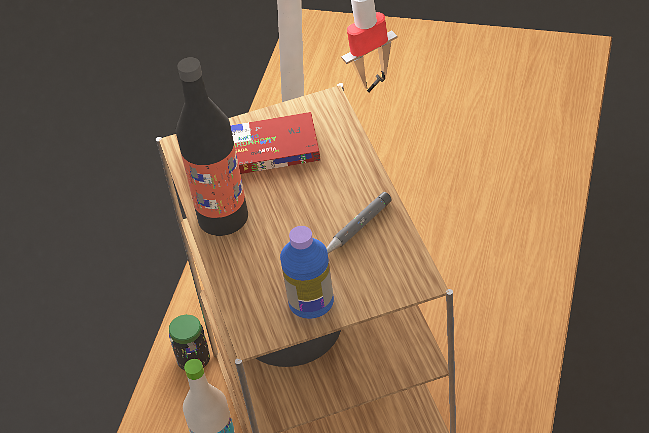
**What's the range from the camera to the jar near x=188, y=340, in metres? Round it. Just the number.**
2.3

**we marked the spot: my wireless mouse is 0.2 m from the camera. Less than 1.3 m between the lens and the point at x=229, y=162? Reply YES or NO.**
NO.

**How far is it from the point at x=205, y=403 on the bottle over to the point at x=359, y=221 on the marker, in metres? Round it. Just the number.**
0.5

